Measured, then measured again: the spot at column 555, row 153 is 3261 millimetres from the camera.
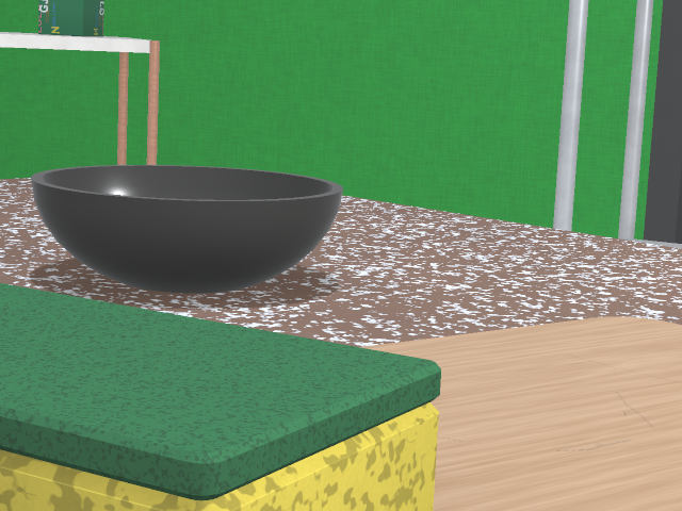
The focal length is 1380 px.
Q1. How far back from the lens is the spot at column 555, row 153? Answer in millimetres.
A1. 3261 millimetres

